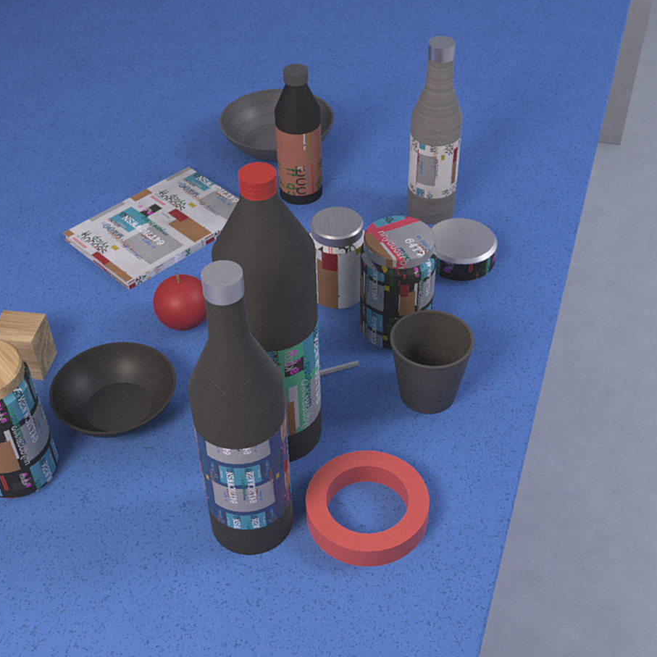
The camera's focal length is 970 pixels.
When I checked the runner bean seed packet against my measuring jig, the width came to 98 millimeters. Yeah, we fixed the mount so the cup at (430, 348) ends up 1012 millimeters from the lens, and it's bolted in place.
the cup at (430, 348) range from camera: 1012 millimeters
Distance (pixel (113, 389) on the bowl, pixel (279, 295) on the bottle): 302 millimeters
